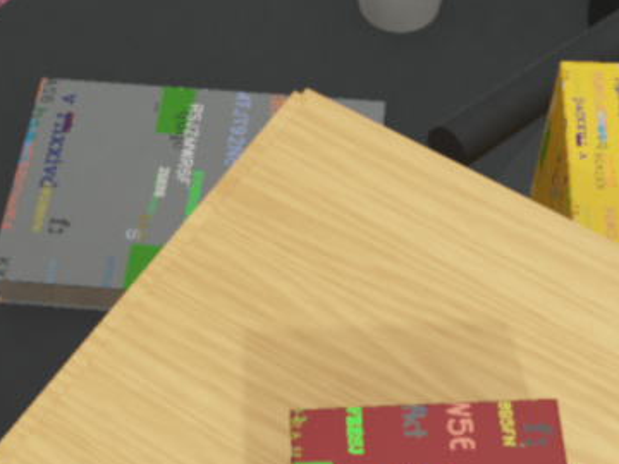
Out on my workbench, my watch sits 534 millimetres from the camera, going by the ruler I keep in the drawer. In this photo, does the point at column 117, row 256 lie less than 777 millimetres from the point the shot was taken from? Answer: yes
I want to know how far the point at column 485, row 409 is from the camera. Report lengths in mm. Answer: about 329 millimetres
